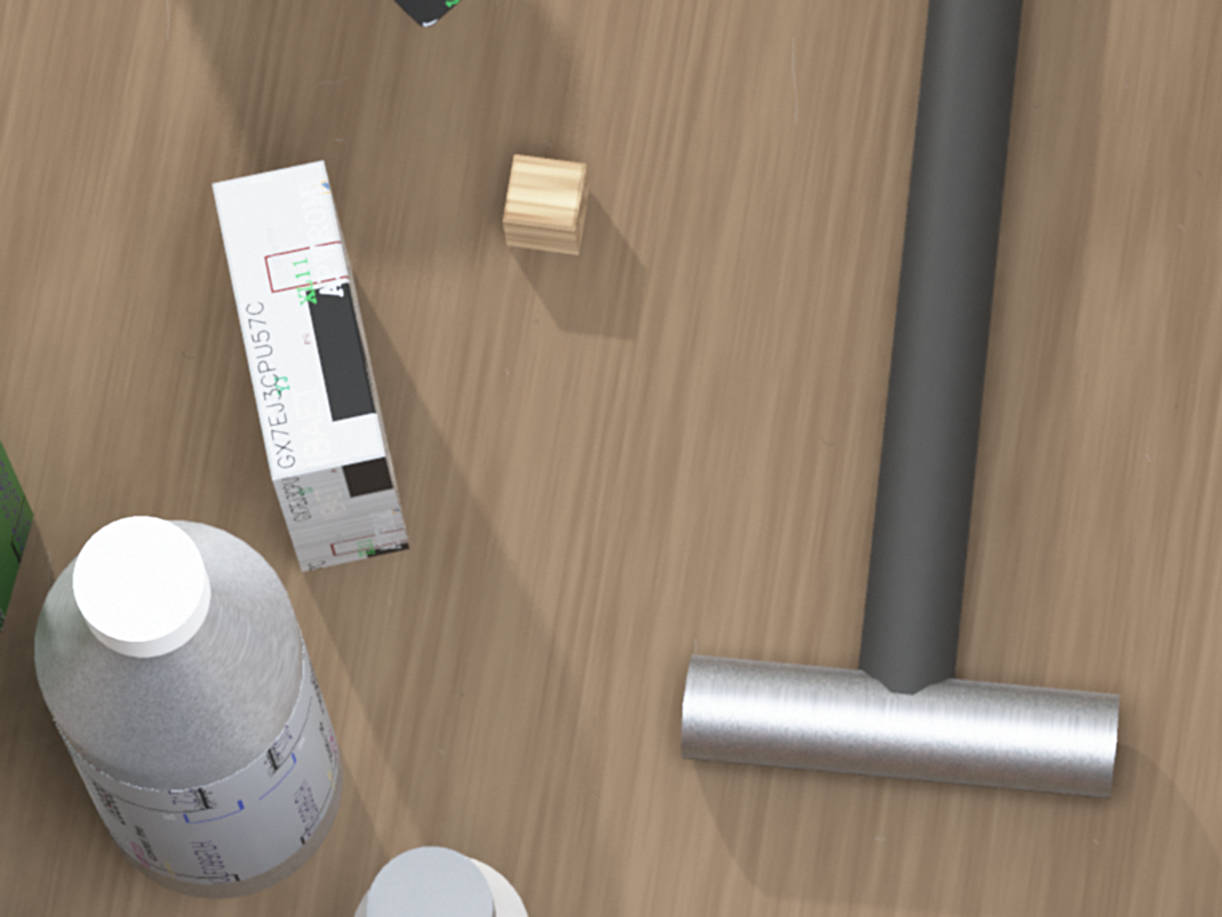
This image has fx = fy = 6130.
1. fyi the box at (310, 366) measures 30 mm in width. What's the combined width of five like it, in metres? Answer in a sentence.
Going by the figure you gave, it's 0.15 m.
